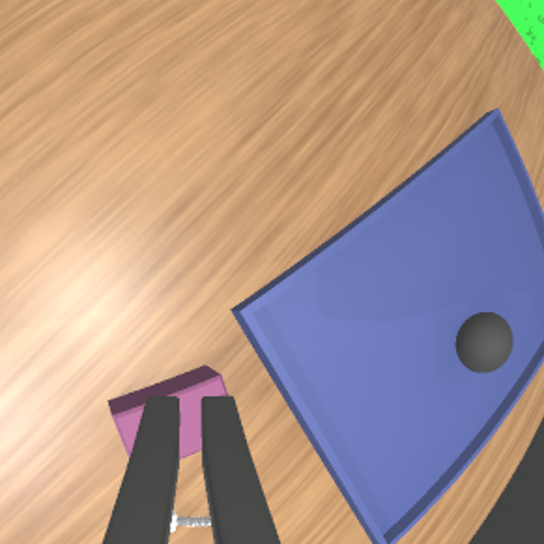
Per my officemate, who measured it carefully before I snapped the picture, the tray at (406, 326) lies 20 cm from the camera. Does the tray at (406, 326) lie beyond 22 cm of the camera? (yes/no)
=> no
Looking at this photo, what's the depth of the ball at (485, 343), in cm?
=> 19 cm
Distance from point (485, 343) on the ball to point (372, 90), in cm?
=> 13 cm
